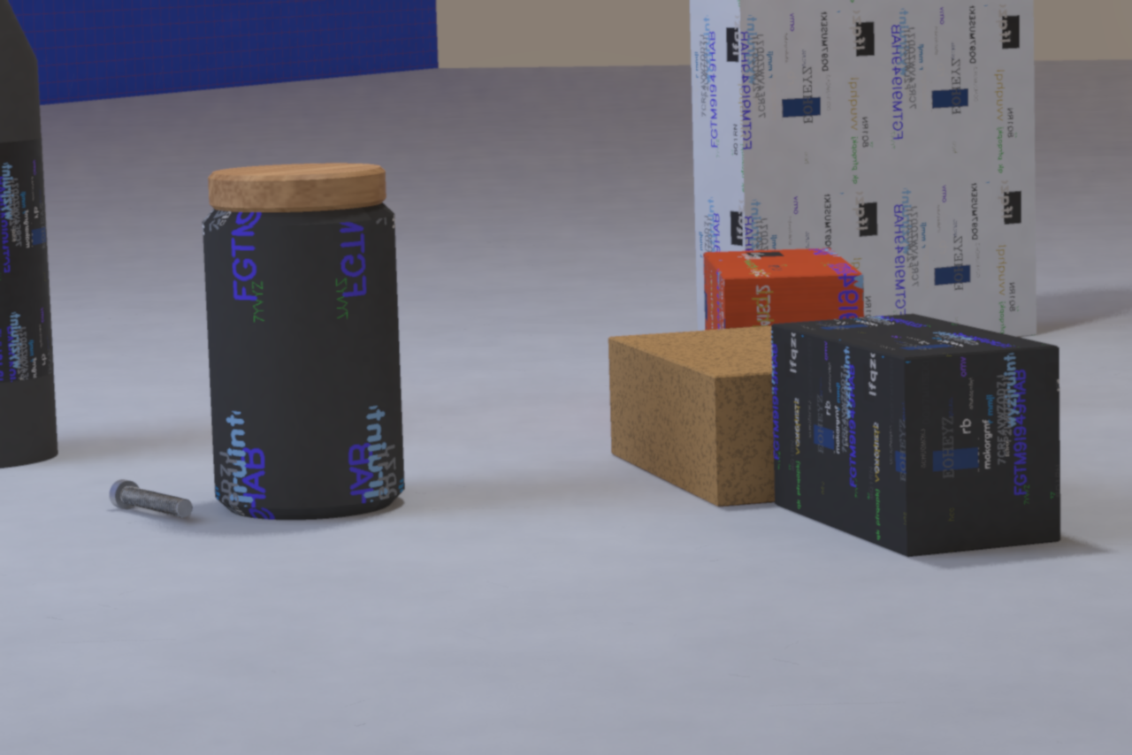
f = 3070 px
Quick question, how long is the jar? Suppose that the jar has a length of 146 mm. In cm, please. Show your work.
Physical size = 14.6 cm, as given
So the length is 14.6 cm.
